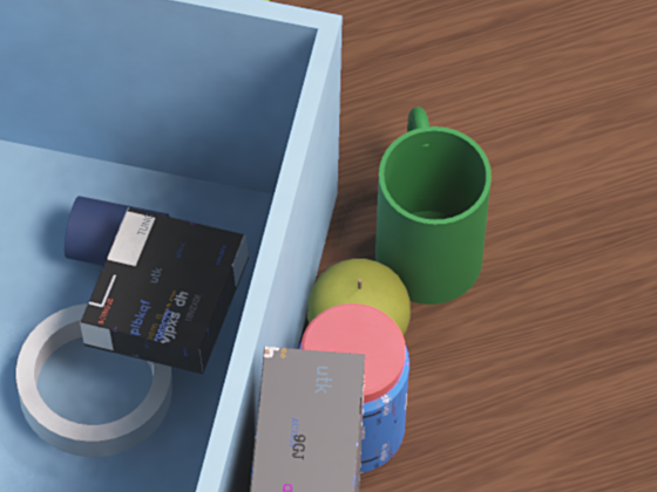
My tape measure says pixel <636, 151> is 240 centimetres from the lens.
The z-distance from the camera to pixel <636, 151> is 240 centimetres.
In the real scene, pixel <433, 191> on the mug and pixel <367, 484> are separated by 20 centimetres, point to point.
